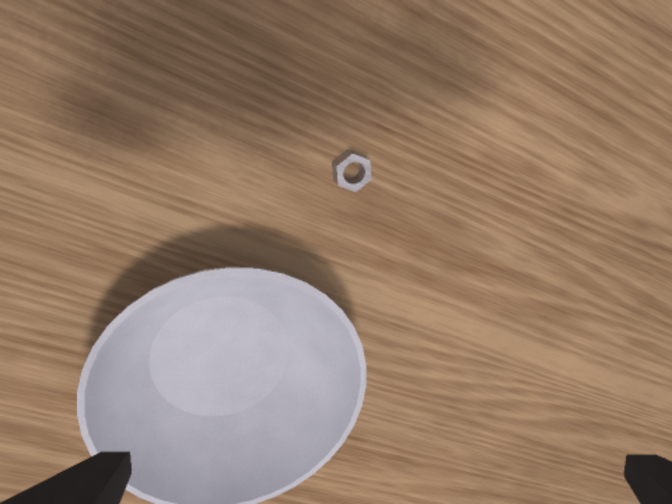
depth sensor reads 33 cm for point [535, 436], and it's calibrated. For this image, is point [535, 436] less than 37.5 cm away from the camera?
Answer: Yes
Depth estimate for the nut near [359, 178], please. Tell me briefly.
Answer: The depth is 24.3 cm.
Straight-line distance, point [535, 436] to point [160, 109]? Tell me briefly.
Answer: Straight line: 24.2 cm.
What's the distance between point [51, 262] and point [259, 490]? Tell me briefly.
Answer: It comes to 12 cm.
